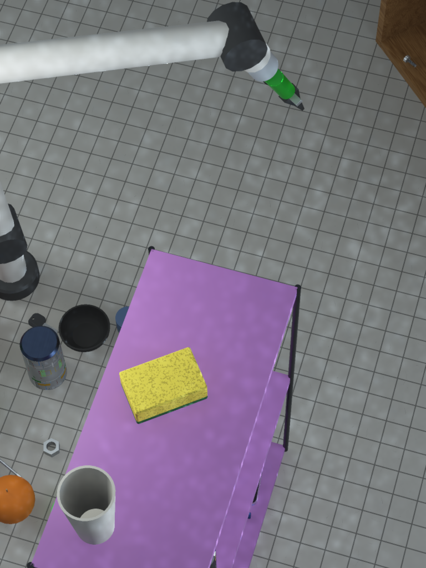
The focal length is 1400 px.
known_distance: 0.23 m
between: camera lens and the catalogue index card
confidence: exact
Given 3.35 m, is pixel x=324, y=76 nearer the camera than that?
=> Yes.
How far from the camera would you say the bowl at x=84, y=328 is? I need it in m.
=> 2.45
